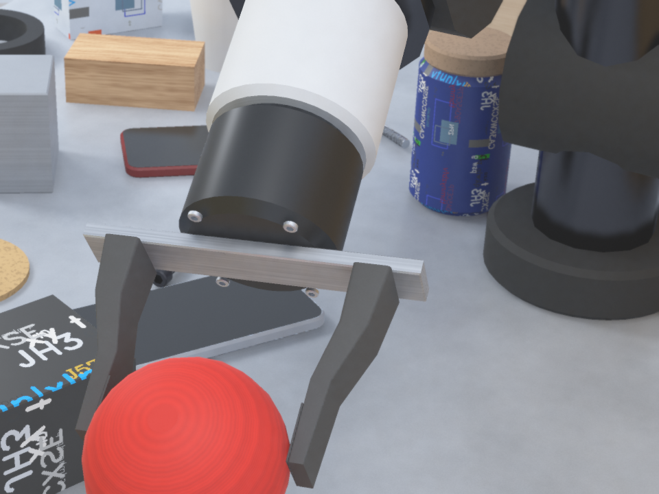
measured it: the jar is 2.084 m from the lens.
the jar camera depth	2.084 m
